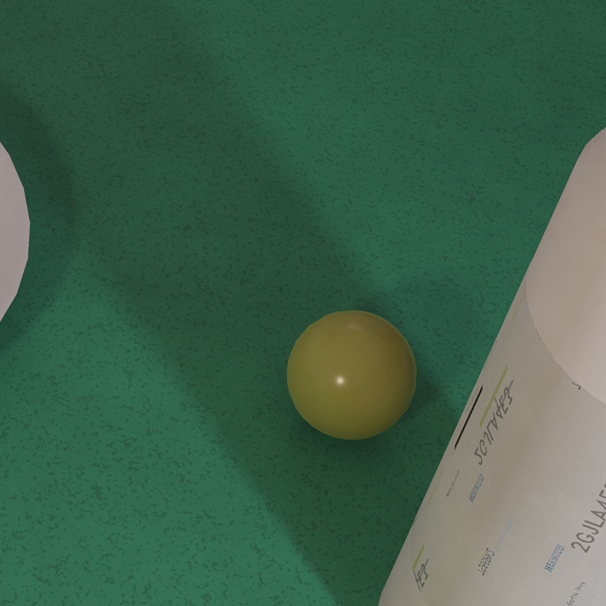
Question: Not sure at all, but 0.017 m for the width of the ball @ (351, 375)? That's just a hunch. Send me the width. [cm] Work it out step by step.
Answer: Distance from the camera ≈ 59.1 cm
Edge pixels: (287, 375), (416, 375)
Apparent span = 416 − 287 = 129 px
Focal length ≈ 1820 px
True span = distance from the camera × apparent span / focal length = 59.1 × 129 / 1820 = 4.2 cm
